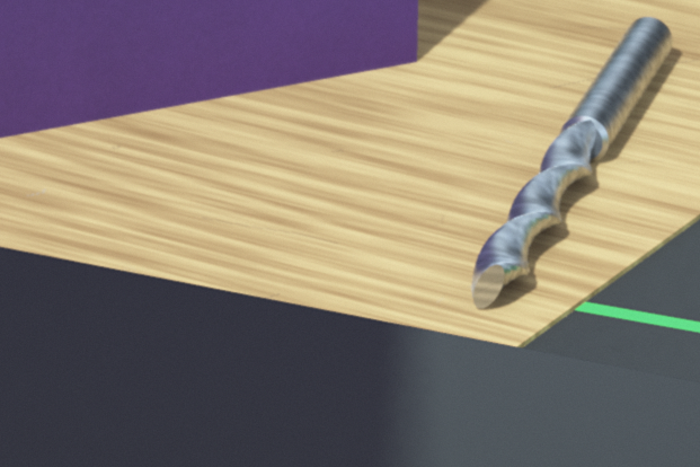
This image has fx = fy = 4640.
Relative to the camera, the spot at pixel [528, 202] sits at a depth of 0.545 m.
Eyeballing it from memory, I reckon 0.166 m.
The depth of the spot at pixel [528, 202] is 0.545 m.
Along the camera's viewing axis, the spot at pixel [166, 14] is 0.578 m out.
